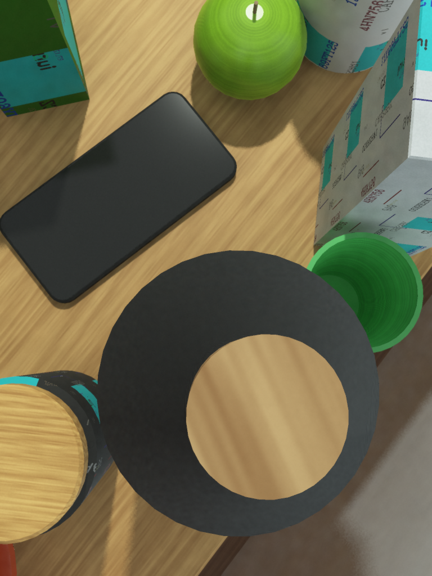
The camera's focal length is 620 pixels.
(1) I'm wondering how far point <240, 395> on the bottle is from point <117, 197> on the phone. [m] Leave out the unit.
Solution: 0.33
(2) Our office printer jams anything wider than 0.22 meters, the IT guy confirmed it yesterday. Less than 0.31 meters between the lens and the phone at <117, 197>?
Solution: no
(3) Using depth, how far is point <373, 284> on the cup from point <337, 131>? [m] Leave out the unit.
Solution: 0.1
